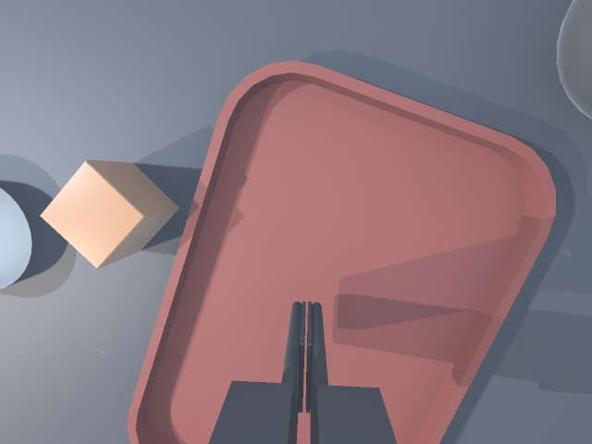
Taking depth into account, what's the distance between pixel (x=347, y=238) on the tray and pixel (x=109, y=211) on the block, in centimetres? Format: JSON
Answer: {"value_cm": 9.1}
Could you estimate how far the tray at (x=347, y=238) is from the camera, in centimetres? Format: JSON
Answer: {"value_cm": 12.8}
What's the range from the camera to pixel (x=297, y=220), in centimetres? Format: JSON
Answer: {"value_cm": 12.8}
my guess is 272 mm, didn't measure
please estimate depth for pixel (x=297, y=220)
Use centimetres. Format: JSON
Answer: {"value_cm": 12.8}
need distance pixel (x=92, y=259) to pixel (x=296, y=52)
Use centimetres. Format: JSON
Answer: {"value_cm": 11.1}
